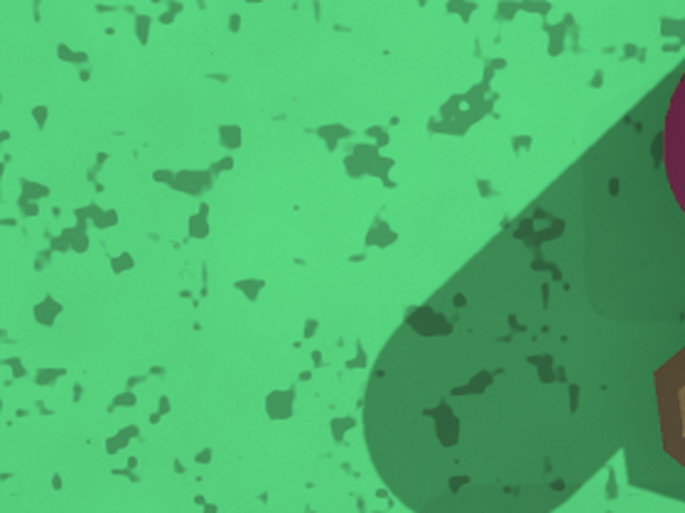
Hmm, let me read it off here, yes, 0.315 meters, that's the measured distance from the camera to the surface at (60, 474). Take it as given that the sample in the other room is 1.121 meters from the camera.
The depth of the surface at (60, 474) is 0.315 meters.
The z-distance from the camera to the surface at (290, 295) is 0.315 meters.
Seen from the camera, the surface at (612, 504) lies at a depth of 0.331 meters.
